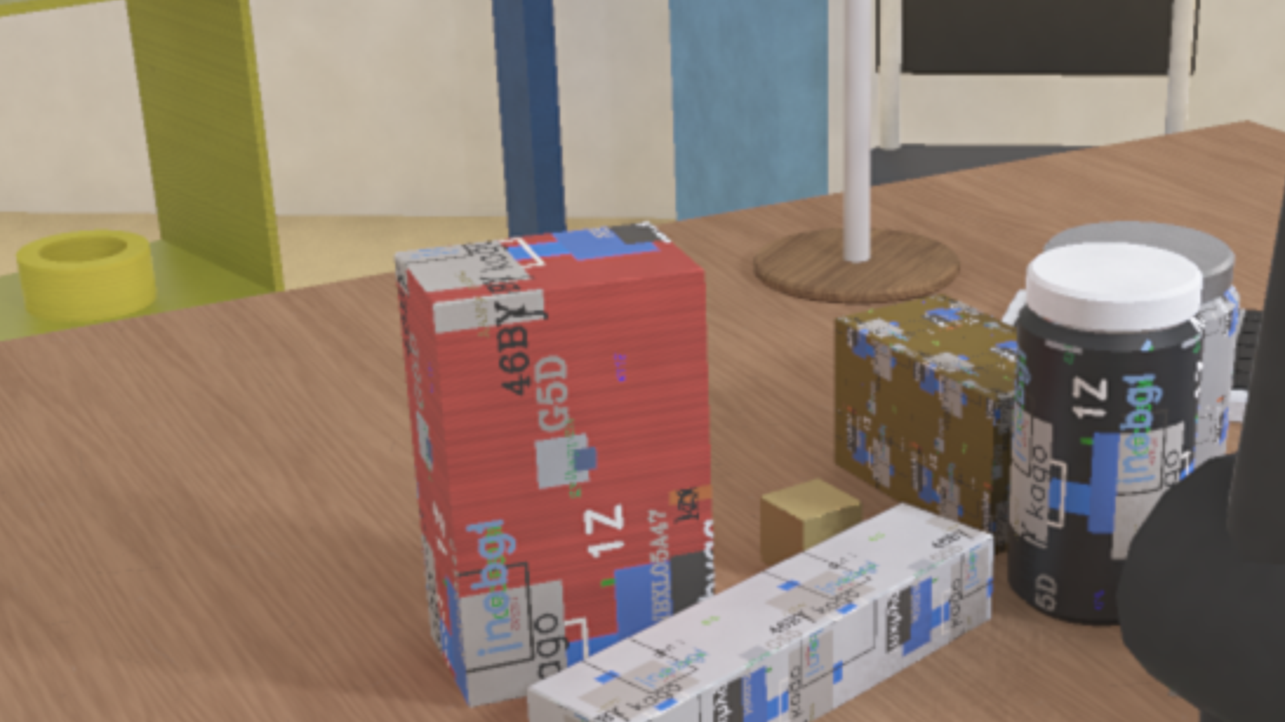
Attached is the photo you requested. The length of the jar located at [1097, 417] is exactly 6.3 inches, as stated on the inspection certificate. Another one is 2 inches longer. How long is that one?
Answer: 8.3 inches.
